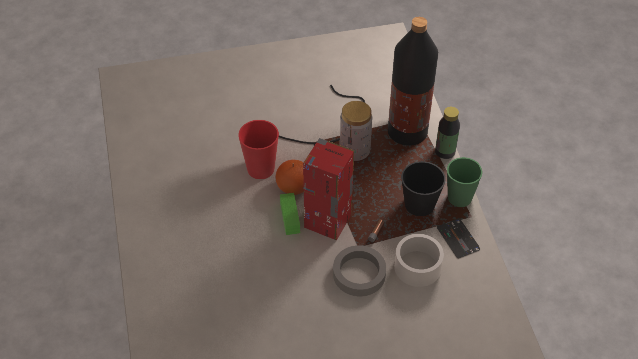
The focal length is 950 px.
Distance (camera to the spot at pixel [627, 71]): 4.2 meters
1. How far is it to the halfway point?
2.1 meters
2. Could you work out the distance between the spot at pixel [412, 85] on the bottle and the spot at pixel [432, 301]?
0.57 meters
